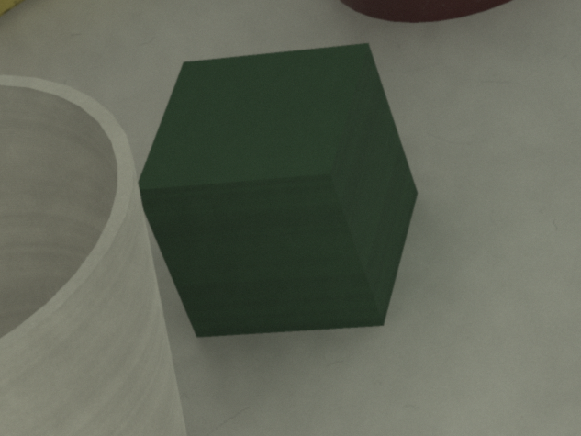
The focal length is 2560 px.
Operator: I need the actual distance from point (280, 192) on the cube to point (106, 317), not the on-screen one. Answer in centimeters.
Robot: Looks like 7.7 cm.
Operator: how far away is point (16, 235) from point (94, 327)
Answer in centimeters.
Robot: Estimated: 7.1 cm.
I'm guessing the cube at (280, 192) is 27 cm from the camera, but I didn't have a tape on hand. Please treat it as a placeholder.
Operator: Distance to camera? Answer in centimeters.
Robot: Its depth is about 51.4 cm.
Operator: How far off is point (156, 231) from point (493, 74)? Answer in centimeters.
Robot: Roughly 10.2 cm in a straight line.
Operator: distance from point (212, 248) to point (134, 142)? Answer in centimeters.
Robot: About 8.6 cm, straight-line.
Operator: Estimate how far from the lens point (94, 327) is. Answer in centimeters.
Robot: Roughly 44.4 cm.
